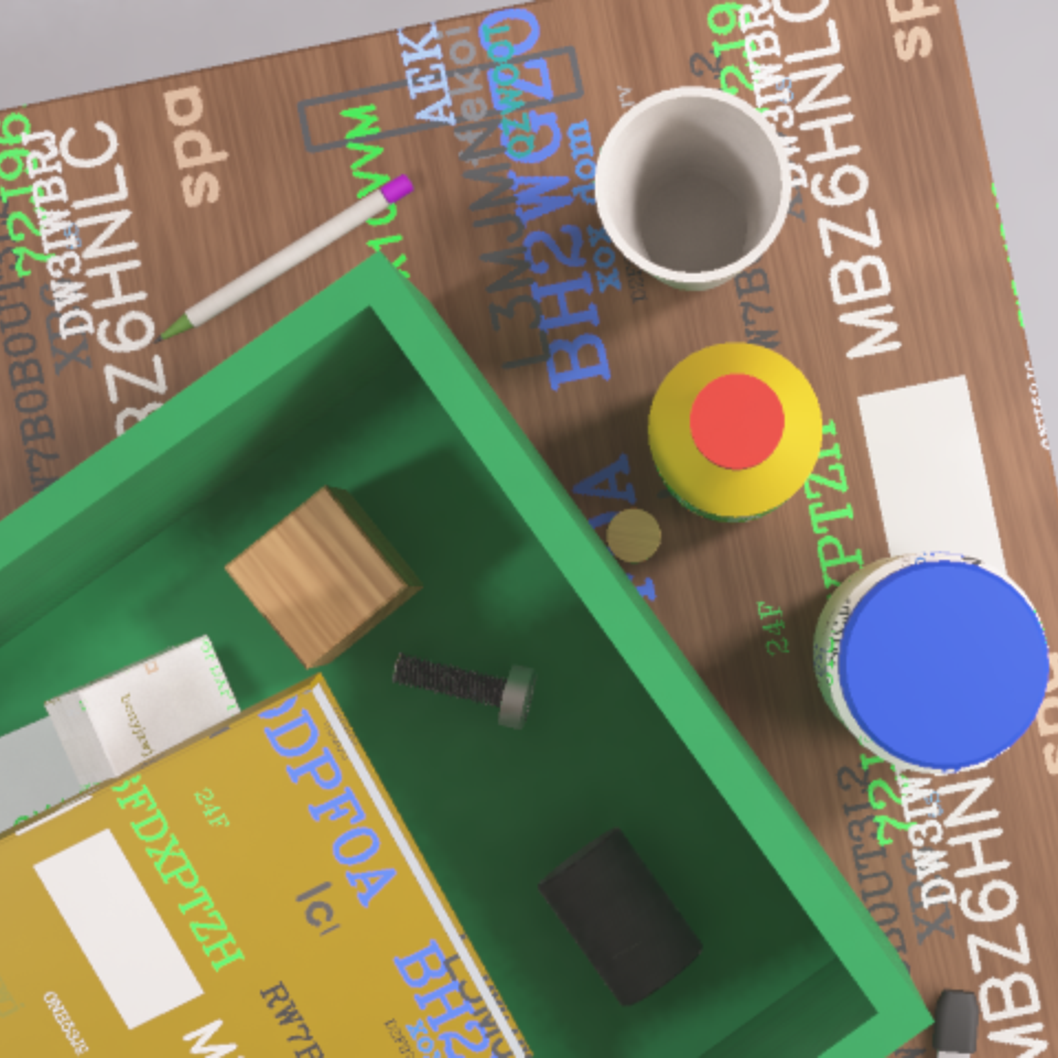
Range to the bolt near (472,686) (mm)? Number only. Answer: 746
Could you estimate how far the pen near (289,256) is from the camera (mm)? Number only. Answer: 762
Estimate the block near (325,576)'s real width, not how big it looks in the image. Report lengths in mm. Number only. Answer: 49
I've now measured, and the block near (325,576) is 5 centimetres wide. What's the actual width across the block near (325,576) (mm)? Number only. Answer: 50
